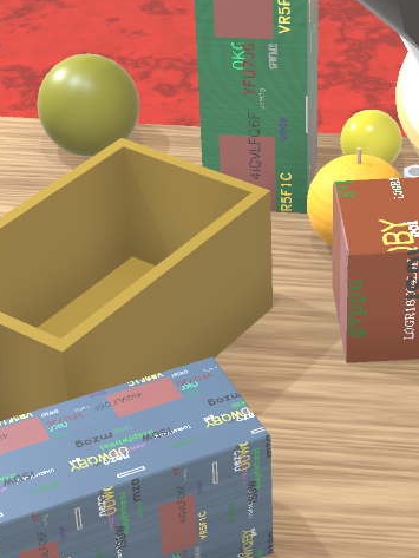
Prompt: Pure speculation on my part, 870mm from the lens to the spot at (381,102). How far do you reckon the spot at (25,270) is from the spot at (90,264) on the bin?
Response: 57mm

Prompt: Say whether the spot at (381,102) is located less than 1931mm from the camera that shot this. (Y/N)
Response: N

